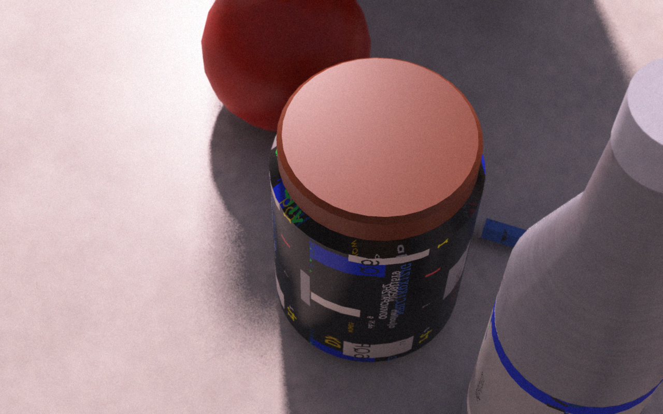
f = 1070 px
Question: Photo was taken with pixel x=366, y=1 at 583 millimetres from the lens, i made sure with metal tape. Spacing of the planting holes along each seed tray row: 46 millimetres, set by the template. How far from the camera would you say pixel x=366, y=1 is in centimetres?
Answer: 58.3 centimeters

